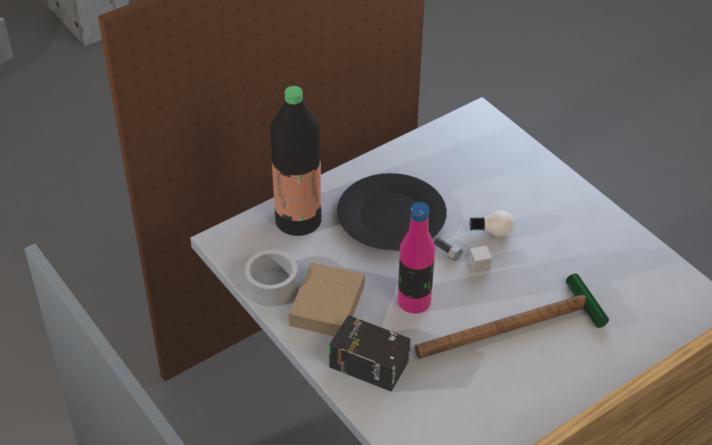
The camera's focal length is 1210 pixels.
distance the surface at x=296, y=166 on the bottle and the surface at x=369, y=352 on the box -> Roughly 1.2 feet
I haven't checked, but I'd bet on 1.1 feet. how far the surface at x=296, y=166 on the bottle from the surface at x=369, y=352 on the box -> Roughly 1.2 feet
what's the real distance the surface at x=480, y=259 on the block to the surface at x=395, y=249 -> Roughly 0.5 feet
